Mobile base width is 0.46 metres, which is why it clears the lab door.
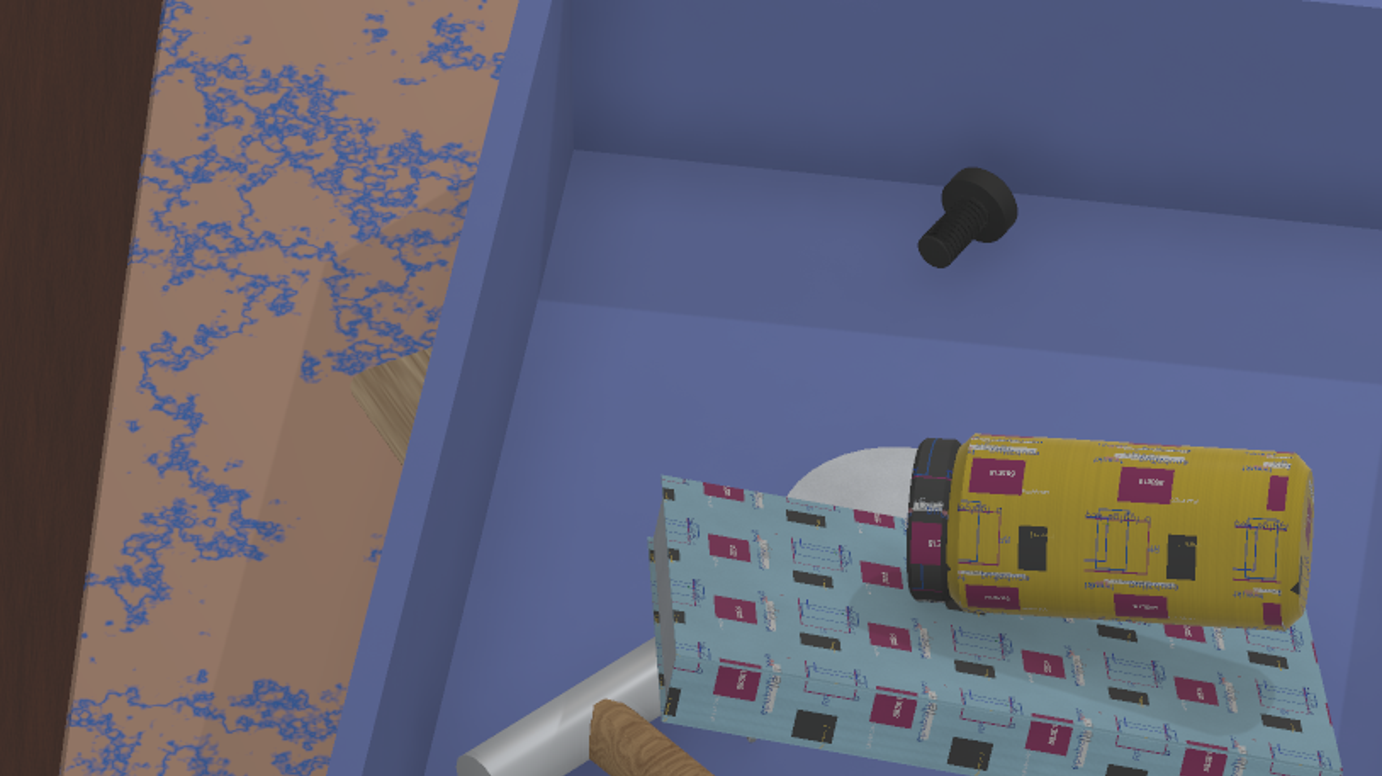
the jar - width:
0.07 metres
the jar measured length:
0.15 metres
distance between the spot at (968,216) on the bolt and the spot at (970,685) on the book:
0.36 metres
